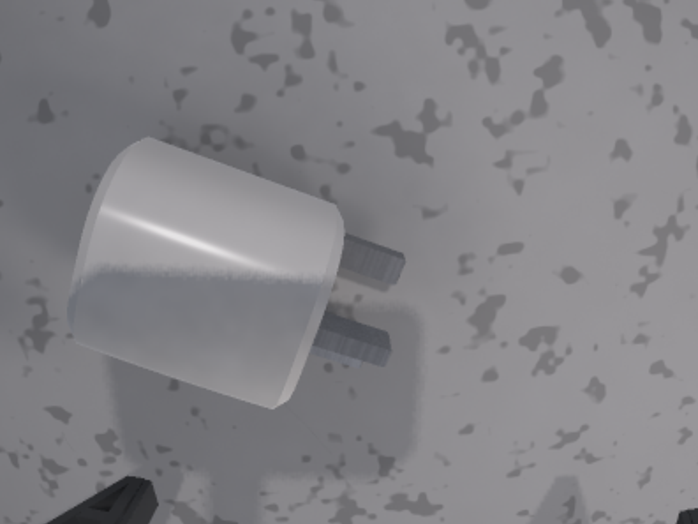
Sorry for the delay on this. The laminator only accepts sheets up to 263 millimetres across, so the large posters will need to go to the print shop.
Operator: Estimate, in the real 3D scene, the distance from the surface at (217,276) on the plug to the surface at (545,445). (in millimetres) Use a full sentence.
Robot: In the real scene, the surface at (217,276) on the plug and the surface at (545,445) are separated by 109 mm, point to point.
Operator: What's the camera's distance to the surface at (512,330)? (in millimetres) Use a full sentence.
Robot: In camera coordinates, the surface at (512,330) has a depth of 167 mm.
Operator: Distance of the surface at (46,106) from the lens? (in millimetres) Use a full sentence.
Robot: In camera coordinates, the surface at (46,106) has a depth of 145 mm.
